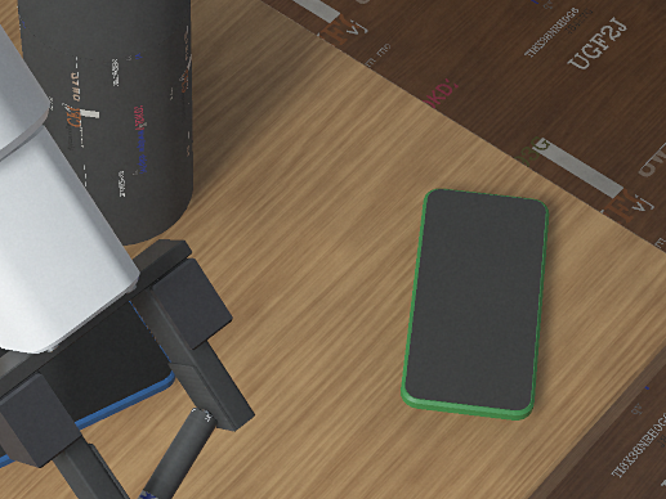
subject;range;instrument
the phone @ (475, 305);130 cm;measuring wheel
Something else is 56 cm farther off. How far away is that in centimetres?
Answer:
186
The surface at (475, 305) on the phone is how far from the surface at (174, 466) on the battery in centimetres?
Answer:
47.6
